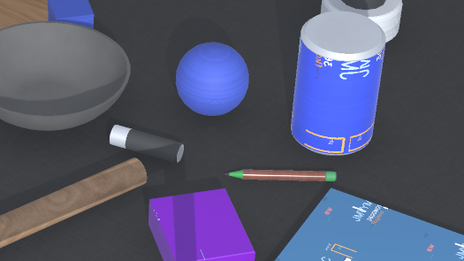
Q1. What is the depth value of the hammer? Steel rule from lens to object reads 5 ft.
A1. Based on your figure, 5 ft.

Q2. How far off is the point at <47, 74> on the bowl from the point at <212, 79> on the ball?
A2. 0.6 ft

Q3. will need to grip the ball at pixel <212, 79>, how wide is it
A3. 0.2 ft

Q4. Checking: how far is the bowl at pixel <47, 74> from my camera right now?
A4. 5.6 ft from the camera.

